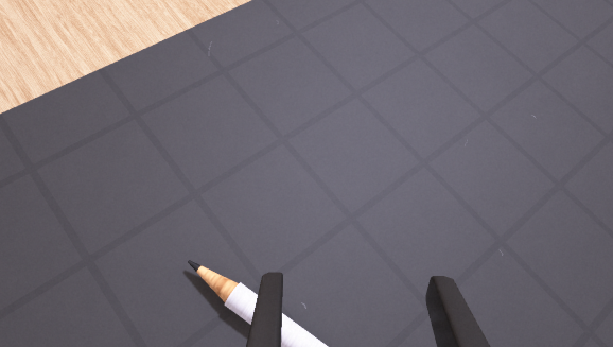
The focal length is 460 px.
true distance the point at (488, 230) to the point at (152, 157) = 155 mm.
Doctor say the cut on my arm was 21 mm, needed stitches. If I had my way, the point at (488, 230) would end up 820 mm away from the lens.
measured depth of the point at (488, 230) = 212 mm.
